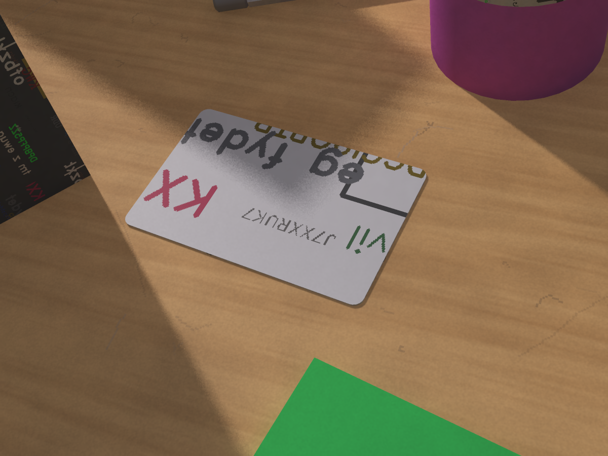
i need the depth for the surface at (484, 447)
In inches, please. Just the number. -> 8.2
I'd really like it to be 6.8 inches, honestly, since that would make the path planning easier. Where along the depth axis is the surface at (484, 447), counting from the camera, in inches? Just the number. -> 8.2
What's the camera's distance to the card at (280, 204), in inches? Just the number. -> 10.5
